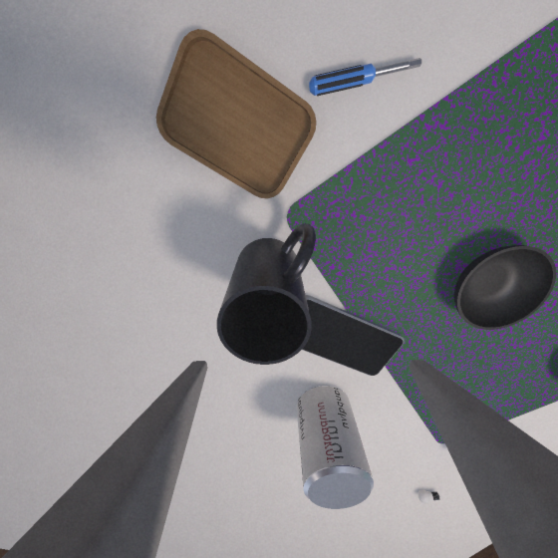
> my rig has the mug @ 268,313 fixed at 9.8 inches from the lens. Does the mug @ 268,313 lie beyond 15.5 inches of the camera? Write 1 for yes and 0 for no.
0
